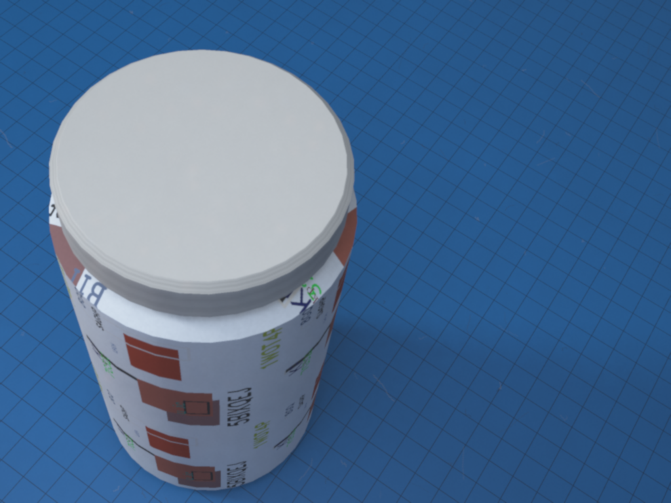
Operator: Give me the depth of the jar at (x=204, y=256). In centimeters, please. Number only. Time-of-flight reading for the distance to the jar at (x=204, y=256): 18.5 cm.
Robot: 18.5
